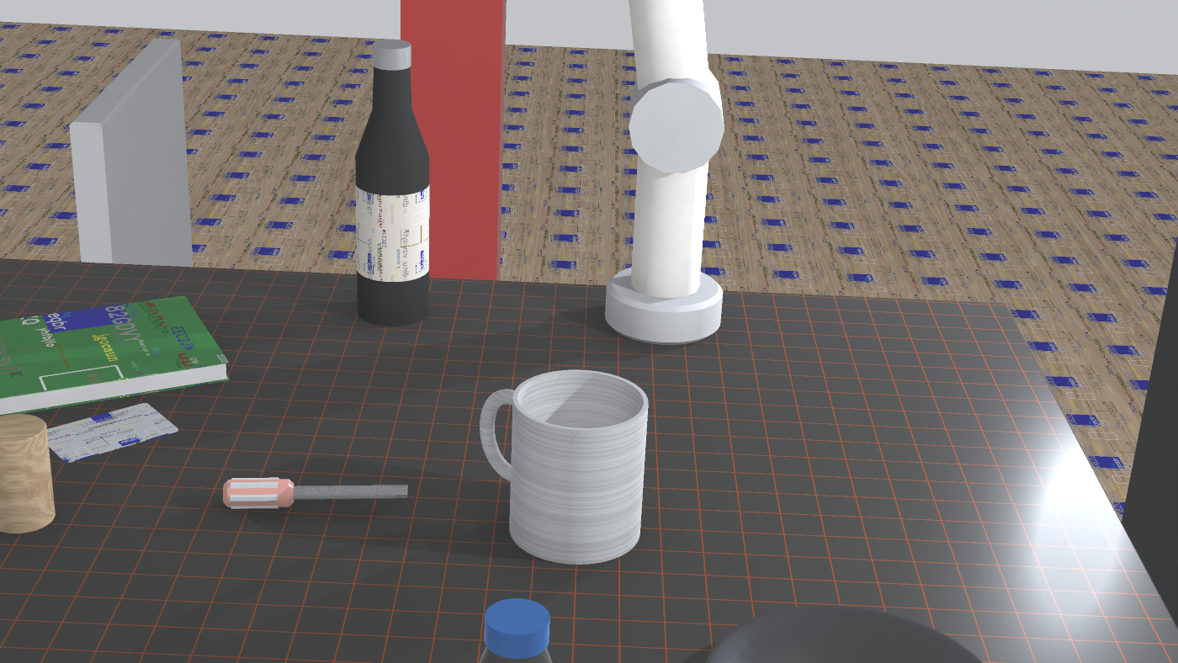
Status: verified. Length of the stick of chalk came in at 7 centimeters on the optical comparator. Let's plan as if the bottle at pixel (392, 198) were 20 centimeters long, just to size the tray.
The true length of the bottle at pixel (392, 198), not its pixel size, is 24 centimeters.
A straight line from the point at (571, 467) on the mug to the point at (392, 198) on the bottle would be 39 centimeters long.
